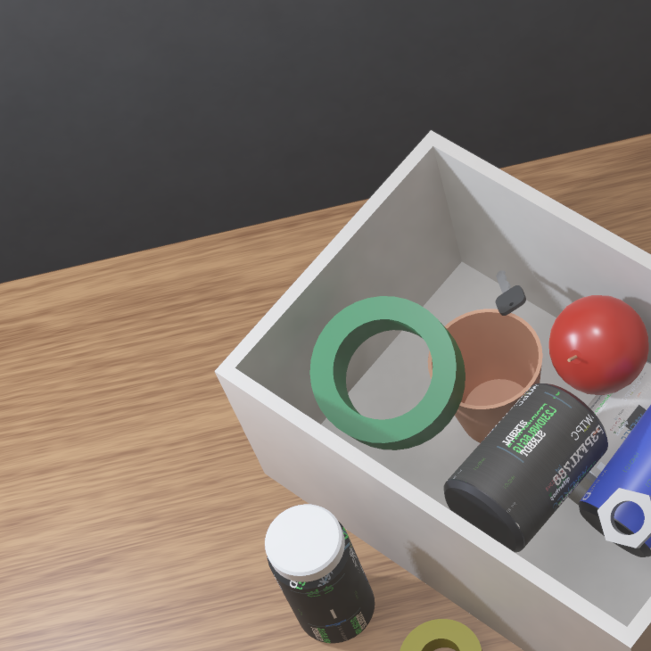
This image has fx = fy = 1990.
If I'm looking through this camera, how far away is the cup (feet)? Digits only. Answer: 5.3
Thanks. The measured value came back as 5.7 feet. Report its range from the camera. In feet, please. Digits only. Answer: 5.7
